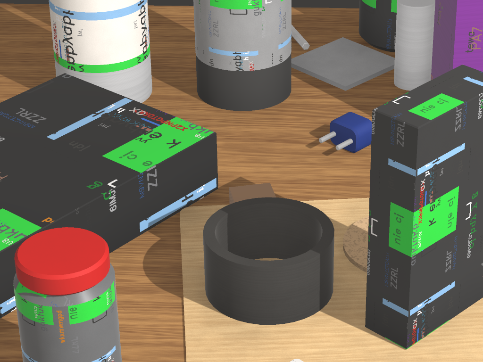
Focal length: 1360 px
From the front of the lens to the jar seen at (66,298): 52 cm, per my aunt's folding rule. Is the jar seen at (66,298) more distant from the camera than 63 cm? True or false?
False
